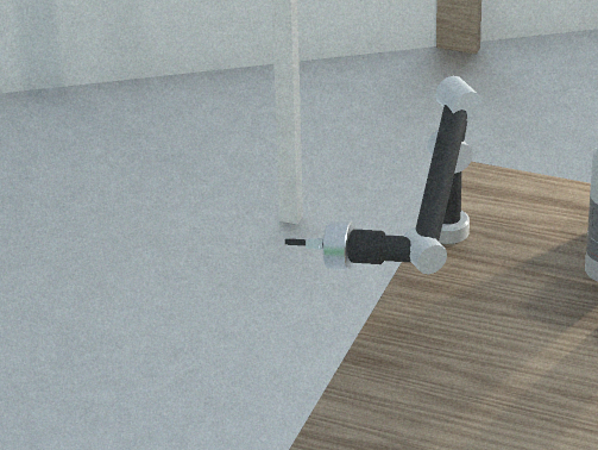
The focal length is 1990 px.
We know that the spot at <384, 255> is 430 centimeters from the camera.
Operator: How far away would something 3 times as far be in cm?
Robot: That would be 1290 centimeters.
